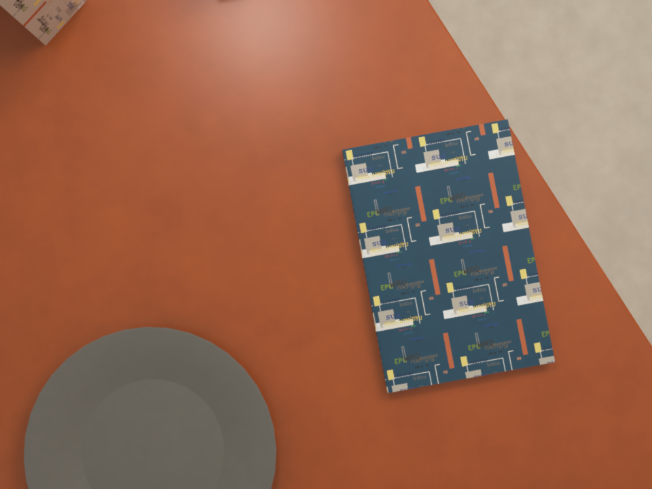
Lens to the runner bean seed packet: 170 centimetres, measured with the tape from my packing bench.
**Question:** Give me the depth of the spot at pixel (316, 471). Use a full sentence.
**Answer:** Relative to the camera, the spot at pixel (316, 471) sits at a depth of 100.3 centimetres.

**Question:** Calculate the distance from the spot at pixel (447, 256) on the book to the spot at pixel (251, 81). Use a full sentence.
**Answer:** The Euclidean distance from the spot at pixel (447, 256) on the book to the spot at pixel (251, 81) measures 25.9 centimetres.

